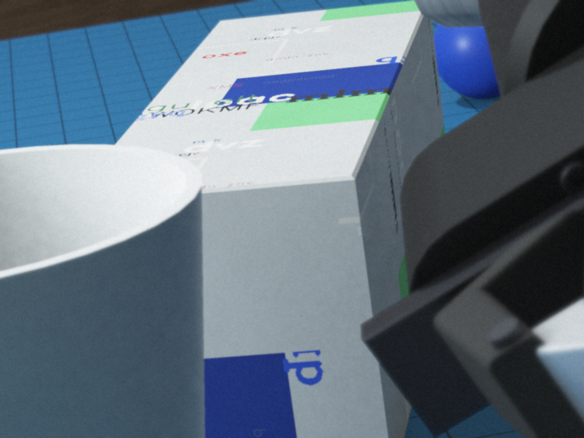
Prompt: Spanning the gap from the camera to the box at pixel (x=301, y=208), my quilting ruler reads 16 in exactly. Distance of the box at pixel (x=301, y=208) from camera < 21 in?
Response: Yes

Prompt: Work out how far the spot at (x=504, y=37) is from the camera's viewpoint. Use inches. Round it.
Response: 11 in

